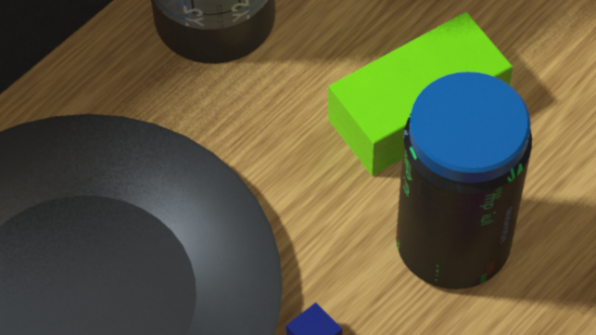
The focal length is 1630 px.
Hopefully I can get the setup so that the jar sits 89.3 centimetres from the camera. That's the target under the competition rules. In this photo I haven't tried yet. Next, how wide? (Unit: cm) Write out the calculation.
Distance ≈ 98.3 cm
Edges: (400, 175), (524, 185)
Apparent size = sqrt((524 - 400)^2 + (185 - 175)^2) = 124 px
True size = distance * apparent size / focal length = 98.3 * 124 / 1630 = 7.5 cm
